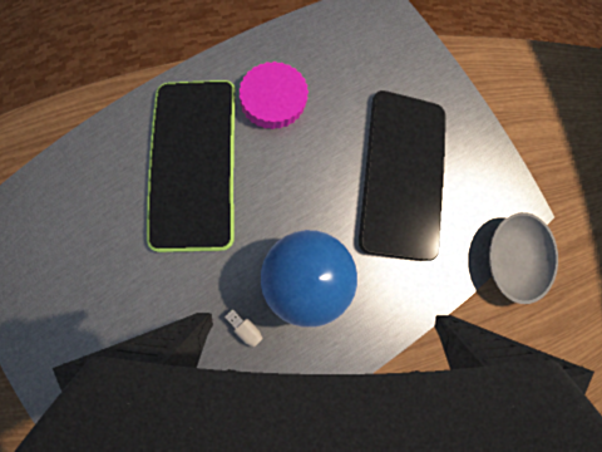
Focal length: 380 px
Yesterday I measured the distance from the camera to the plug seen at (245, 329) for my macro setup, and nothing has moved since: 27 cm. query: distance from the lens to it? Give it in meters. 0.27 meters
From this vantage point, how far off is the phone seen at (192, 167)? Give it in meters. ~0.284 meters
